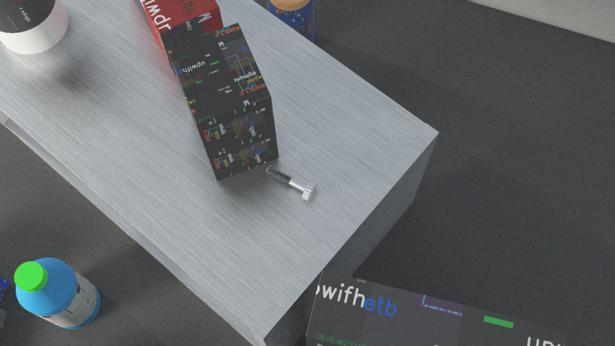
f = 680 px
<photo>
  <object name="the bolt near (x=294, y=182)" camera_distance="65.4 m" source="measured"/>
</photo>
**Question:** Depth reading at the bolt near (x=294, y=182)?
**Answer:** It looks closer to 65.4cm, so I'd double-check that 65.4 m.

